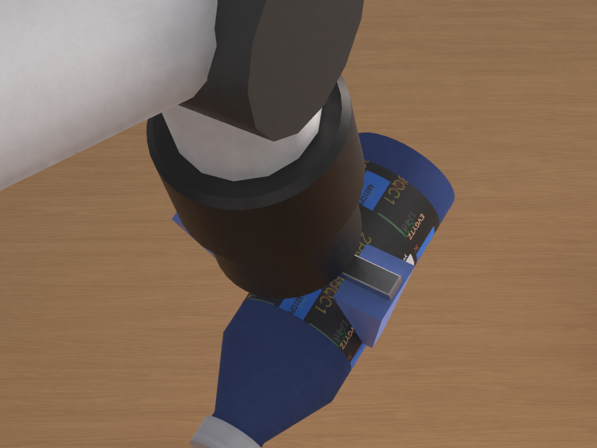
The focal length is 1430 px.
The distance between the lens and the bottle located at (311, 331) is 61.8 cm.
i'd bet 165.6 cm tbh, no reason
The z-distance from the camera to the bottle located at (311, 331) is 61.8 cm.
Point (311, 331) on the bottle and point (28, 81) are 29.6 cm apart.
